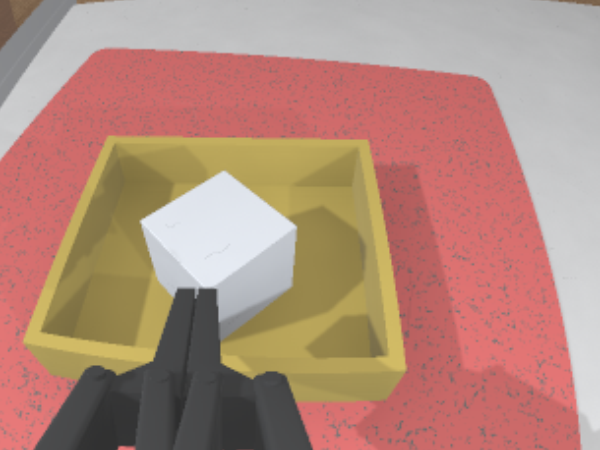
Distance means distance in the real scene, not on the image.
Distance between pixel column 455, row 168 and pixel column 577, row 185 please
4 inches.
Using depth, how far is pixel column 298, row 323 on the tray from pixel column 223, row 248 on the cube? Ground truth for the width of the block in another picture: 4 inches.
2 inches.
